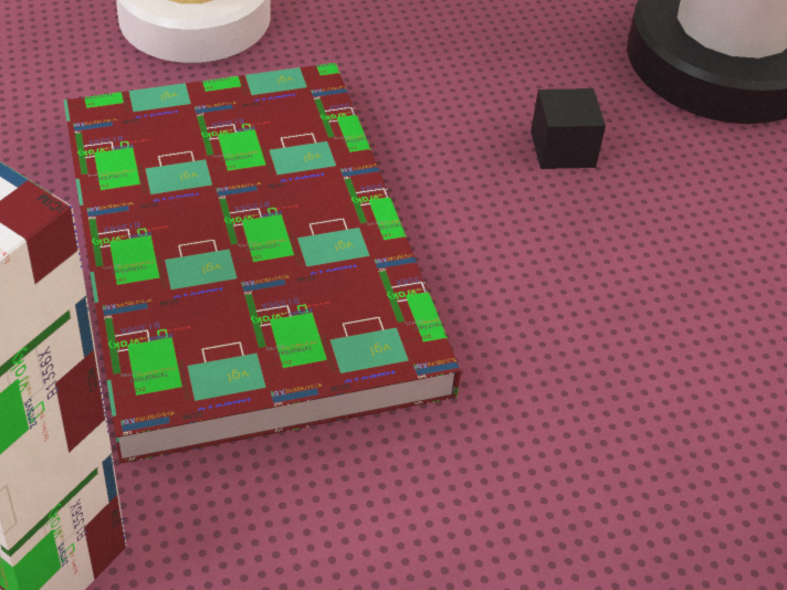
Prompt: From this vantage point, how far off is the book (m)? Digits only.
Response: 0.673

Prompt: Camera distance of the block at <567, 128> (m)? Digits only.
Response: 0.744

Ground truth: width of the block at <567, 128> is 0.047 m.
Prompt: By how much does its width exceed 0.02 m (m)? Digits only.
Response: 0.027

